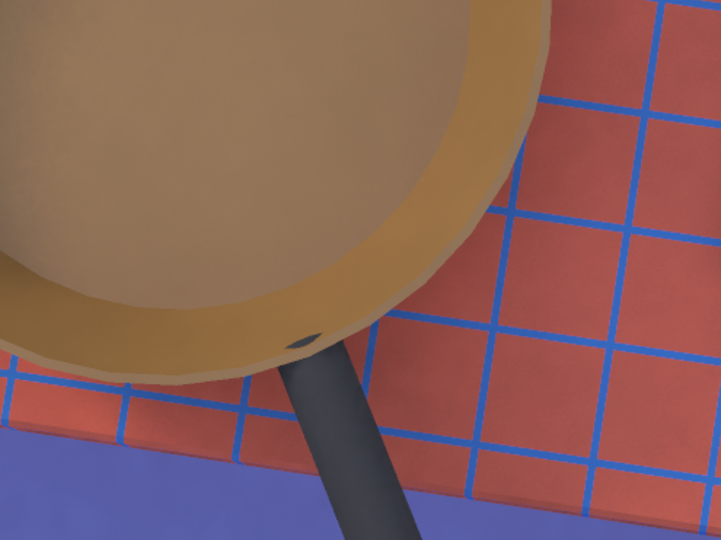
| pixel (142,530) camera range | 2.07 m. |
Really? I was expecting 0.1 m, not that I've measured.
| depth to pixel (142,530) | 2.07 m. |
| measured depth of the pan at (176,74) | 1.46 m. |
